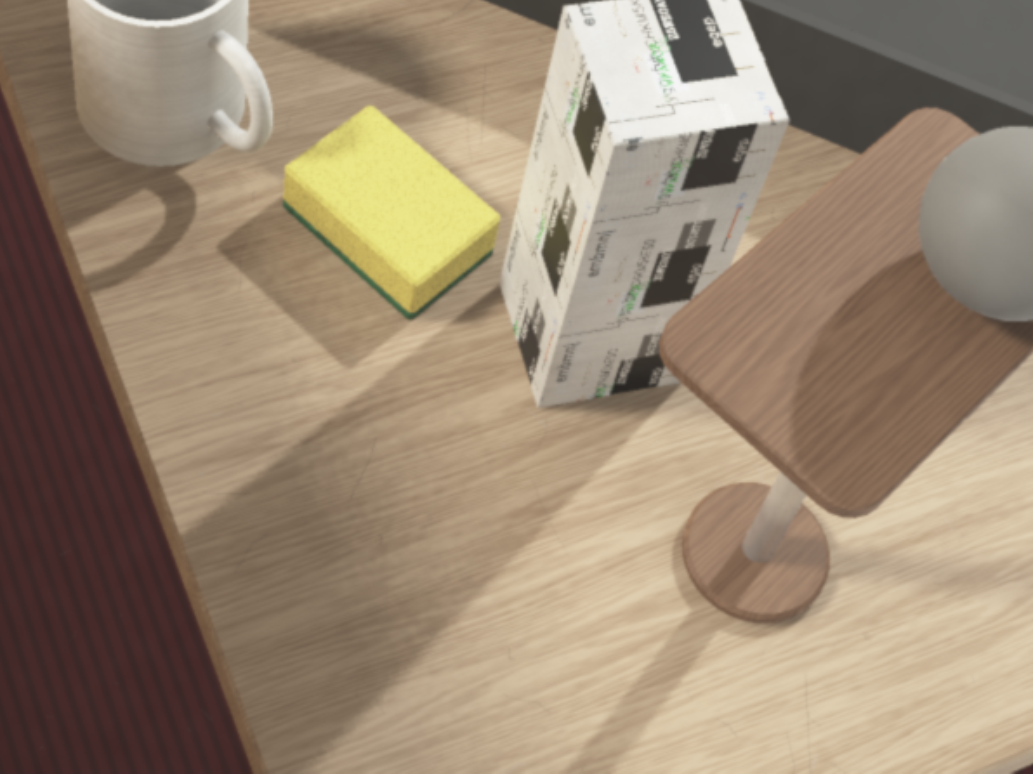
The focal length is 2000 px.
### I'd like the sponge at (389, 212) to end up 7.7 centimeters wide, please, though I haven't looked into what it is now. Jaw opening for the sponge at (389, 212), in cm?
About 6.4 centimeters.

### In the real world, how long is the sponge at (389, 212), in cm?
About 9.3 centimeters.

